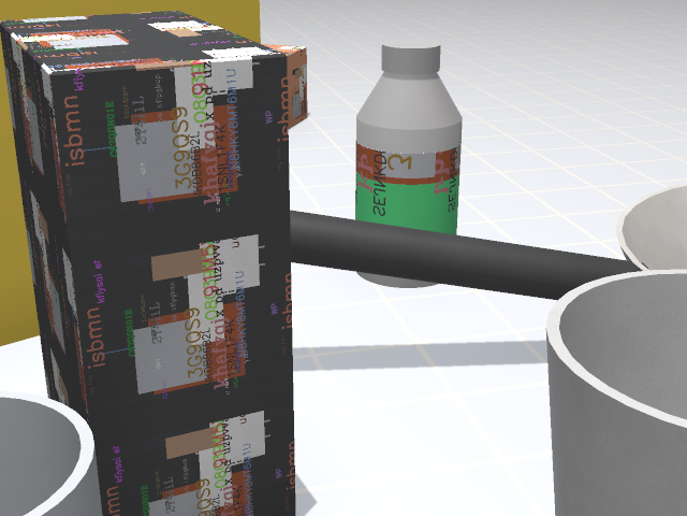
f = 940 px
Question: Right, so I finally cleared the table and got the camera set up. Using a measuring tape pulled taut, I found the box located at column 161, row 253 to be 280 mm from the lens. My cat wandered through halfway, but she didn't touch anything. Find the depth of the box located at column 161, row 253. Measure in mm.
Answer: 280

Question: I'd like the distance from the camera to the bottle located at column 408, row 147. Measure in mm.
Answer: 505

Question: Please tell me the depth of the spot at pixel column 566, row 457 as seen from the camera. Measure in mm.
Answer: 230

